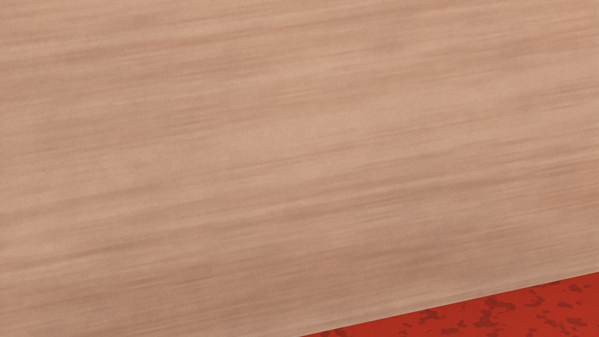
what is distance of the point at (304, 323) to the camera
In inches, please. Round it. The range from the camera to the point at (304, 323) is 25 inches.
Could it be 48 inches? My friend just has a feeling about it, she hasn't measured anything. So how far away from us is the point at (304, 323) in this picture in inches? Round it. The point at (304, 323) sits 25 inches from the camera.
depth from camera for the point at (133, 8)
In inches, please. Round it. Relative to the camera, the point at (133, 8) sits at a depth of 21 inches.
